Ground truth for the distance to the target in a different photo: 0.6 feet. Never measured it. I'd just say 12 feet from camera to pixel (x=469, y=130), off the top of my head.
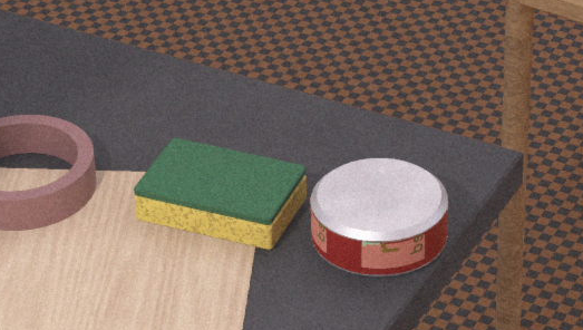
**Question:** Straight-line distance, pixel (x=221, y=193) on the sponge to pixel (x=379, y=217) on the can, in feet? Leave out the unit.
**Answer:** 0.3

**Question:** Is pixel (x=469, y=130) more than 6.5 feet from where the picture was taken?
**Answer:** Yep

